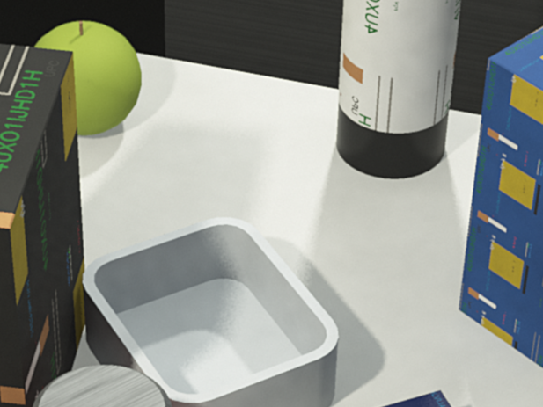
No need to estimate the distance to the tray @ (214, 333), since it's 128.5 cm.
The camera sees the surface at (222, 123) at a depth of 146.1 cm.
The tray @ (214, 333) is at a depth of 128.5 cm.
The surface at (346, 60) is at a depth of 137.7 cm.
